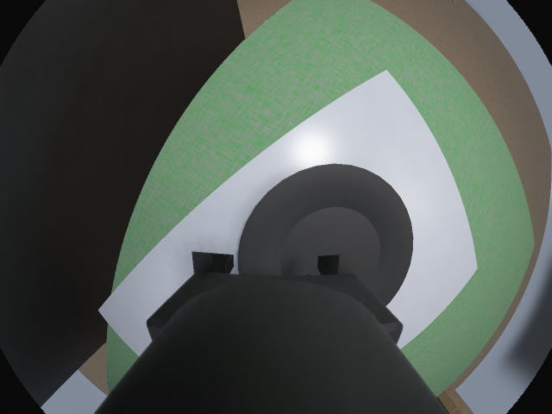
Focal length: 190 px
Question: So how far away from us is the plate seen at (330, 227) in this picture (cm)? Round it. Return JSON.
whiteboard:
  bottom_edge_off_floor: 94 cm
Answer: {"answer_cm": 21}

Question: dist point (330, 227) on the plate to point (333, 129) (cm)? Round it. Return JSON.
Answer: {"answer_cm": 11}

